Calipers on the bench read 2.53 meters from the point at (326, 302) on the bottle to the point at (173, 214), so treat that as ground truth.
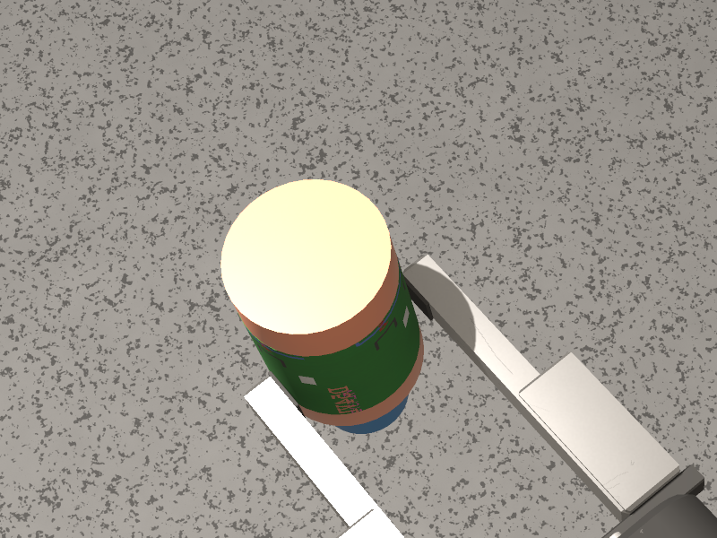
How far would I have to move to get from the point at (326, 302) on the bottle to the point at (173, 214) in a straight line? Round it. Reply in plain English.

As the crow flies, the point at (326, 302) on the bottle to the point at (173, 214) is 2.53 meters.

